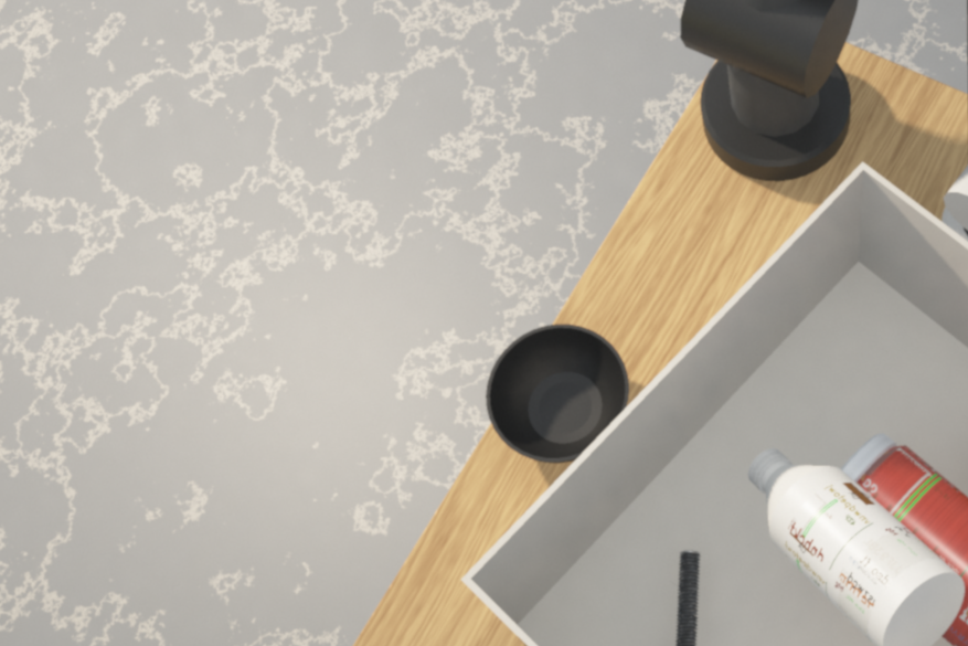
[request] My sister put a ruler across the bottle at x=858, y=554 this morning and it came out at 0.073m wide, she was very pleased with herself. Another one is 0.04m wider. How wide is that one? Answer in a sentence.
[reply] Going by the figure you gave, it's 0.113m.
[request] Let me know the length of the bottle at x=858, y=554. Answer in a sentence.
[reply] It's 0.191m long.
